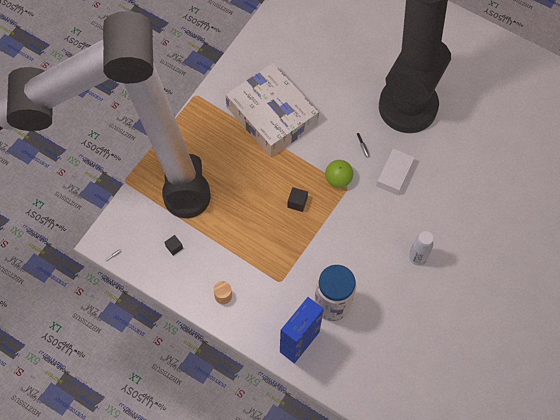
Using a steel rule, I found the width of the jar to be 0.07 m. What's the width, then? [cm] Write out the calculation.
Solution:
Real size = 7.0 cm (given)
Answer: 7.0 cm
